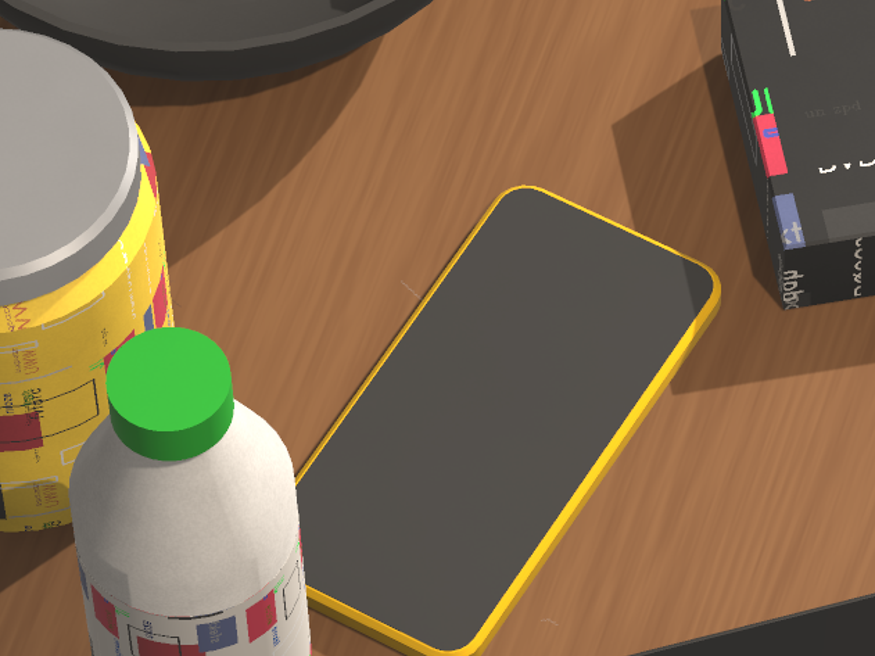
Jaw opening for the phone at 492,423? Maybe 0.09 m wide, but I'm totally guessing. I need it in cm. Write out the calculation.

Depth ~ 179.7 cm
Opposite edges: (386, 351), (591, 493)
Apparent span = sqrt((591 - 386)**2 + (493 - 351)**2) = 249 px
Focal length ~ 6850 px
Real span = depth * apparent span / focal length = 179.7 * 249 / 6850 = 6.5 cm
